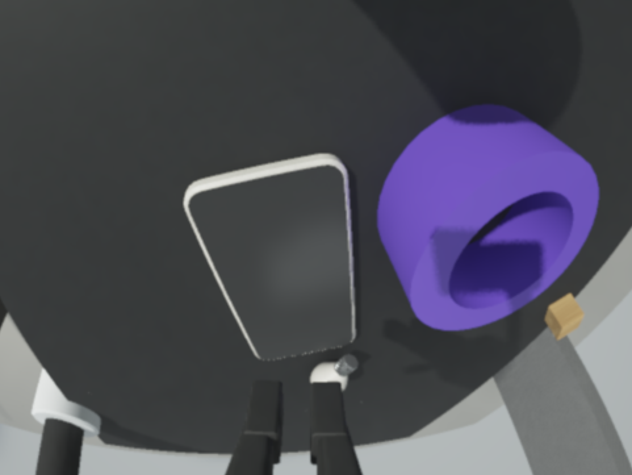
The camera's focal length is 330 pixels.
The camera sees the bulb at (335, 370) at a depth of 24.5 cm.
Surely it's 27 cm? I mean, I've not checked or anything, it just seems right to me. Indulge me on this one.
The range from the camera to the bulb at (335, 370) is 24.5 cm.
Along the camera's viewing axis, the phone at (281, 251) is 16.6 cm out.
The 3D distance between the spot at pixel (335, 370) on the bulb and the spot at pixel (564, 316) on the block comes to 25 cm.
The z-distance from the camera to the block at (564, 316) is 27.8 cm.
